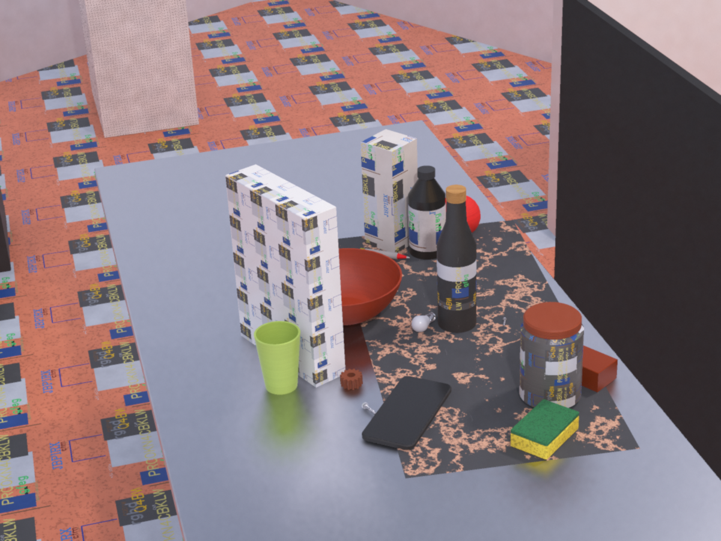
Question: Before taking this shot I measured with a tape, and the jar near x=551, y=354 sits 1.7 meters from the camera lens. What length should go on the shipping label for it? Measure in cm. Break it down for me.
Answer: Distance from the camera = 170.0 cm, as given
Edge pixels: (550, 400), (552, 301)
Apparent size = √((552 − 550)² + (400 − 301)²) = 99 px
Focal length ≈ 1350 px
Real size = distance from the camera × apparent size / focal length = 170.0 × 99 / 1350 = 12.5 cm
